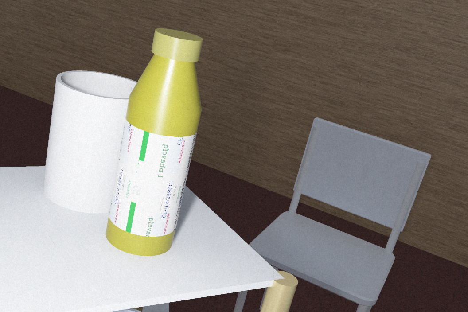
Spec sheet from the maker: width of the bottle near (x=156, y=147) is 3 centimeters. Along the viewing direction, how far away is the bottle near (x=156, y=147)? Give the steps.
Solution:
Actual span = 3.0 cm, as given
Edges: (122, 135), (193, 149)
Span in pixels = sqrt((193 - 122)^2 + (149 - 135)^2) = 72 px
Focal length: about 580 px
Depth = focal length * actual span / span in pixels = 580 * 3.0 / 72 = 24.2 cm
